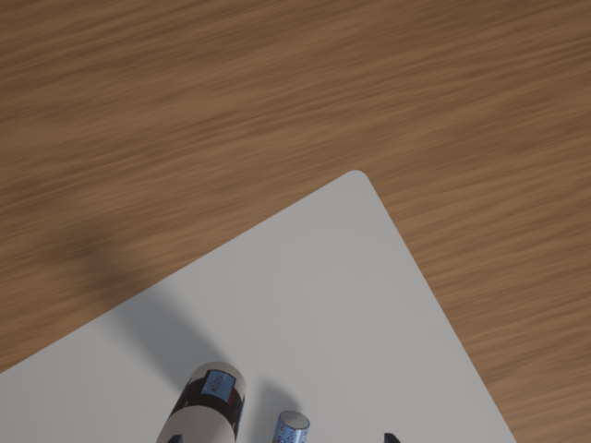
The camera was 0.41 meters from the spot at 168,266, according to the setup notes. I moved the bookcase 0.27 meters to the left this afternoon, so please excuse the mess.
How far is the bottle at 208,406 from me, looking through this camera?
0.33 meters
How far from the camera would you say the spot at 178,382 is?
0.42 meters
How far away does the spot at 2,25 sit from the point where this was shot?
0.39 meters
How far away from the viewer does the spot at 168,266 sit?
0.41 meters
